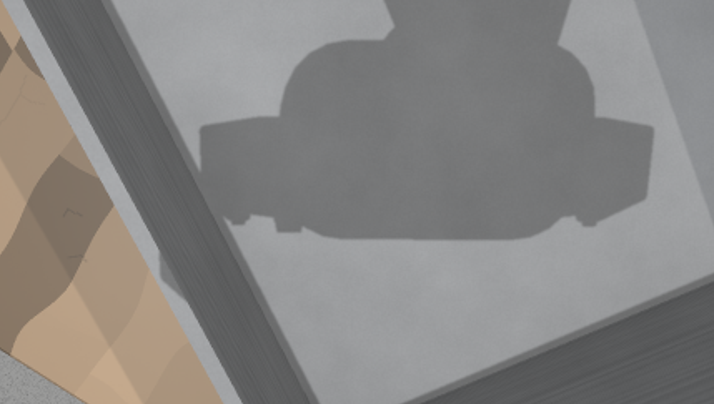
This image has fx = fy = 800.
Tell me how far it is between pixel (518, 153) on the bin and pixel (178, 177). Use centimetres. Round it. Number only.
11

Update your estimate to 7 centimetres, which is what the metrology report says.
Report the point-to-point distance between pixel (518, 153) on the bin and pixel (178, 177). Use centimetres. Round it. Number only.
7

